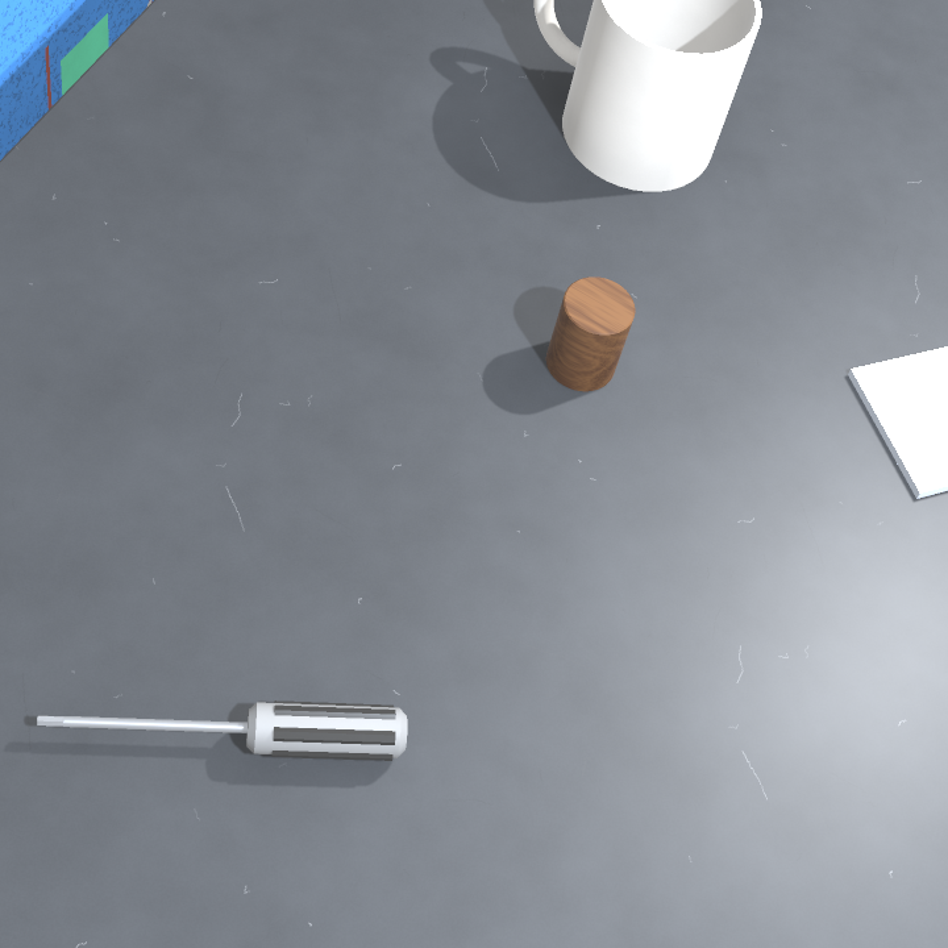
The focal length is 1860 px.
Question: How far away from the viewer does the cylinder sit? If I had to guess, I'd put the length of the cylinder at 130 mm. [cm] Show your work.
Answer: Physical span ≈ 5.4 cm
Opposite edges: (571, 388), (607, 280)
Span in pixels = √((607 - 571)² + (388 - 280)²) = 114 px
Depth = focal length × physical span / span in pixels = 1860 × 5.4 / 114 = 88.1 cm
